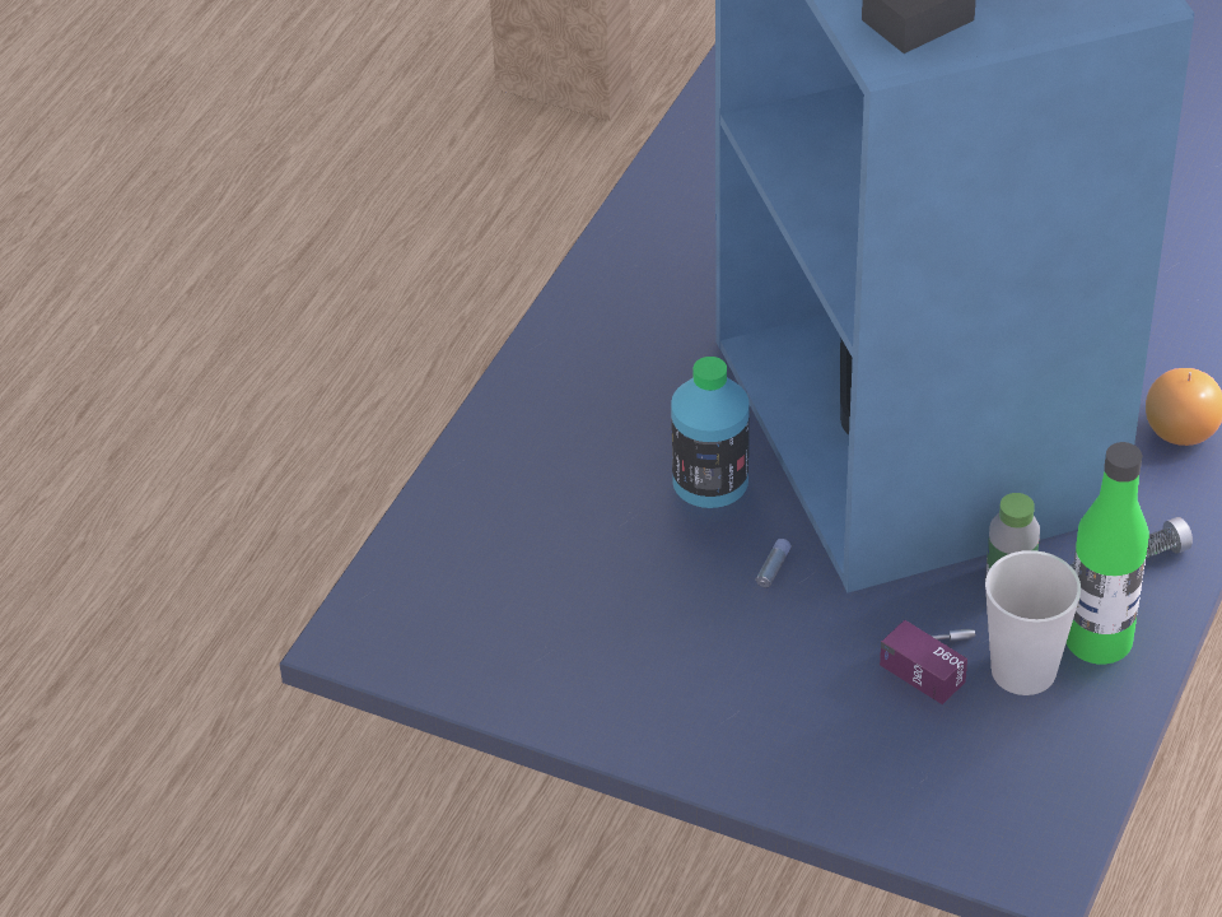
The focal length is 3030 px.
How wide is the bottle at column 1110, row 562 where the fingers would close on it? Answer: About 0.06 m.
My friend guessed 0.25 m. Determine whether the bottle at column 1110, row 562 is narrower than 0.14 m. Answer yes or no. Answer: yes
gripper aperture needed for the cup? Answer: About 0.07 m across.
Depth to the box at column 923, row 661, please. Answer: The camera is 2.6 m from the box at column 923, row 661.
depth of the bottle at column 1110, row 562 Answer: Estimated at 2.56 m.
